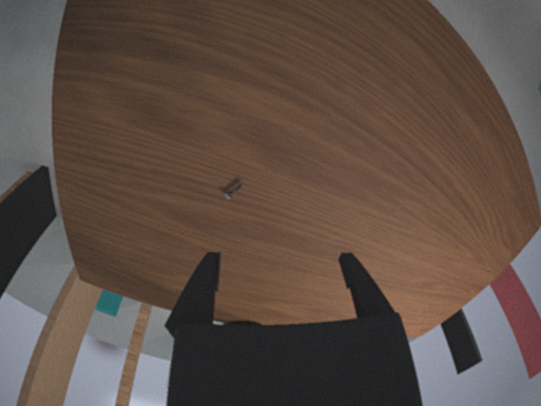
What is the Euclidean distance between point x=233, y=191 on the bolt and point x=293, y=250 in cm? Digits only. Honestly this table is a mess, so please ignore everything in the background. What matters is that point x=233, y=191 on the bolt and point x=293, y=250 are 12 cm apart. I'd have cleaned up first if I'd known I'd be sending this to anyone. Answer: 12
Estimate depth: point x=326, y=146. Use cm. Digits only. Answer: 21.7
